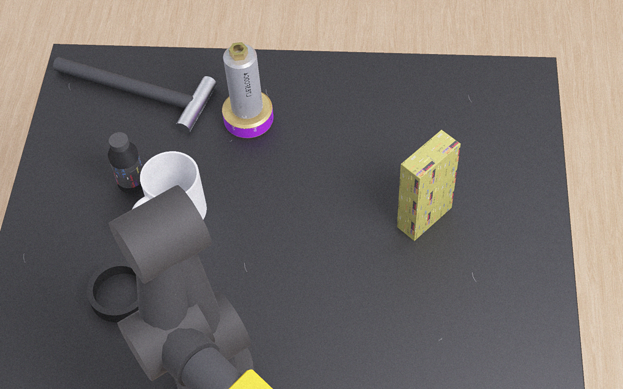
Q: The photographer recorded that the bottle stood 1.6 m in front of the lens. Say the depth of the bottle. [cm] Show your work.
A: Depth = 160.0 cm (from the question)
Answer: 160.0 cm
